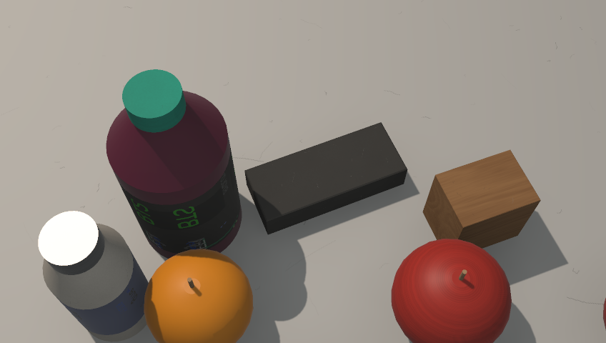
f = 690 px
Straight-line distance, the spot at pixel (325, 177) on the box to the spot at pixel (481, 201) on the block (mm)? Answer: 103
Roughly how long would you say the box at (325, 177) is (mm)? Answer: 103
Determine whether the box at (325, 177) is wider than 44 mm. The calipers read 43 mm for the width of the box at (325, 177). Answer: Nope.
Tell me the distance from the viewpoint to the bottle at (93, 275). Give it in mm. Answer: 341
